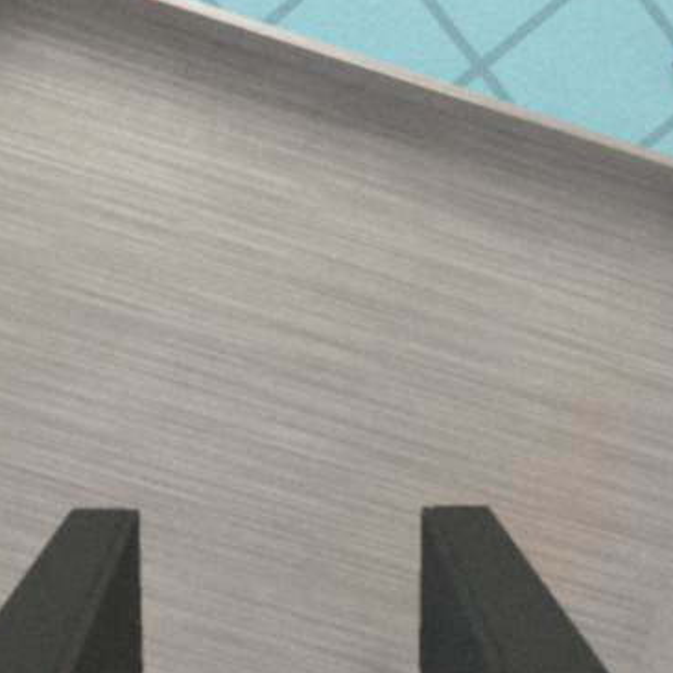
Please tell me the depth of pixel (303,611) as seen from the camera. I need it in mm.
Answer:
Approx. 281 mm
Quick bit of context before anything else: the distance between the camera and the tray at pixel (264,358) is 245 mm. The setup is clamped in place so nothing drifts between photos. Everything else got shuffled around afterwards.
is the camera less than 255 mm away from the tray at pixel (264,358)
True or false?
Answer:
True
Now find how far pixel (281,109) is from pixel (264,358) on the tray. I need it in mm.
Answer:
Approx. 73 mm
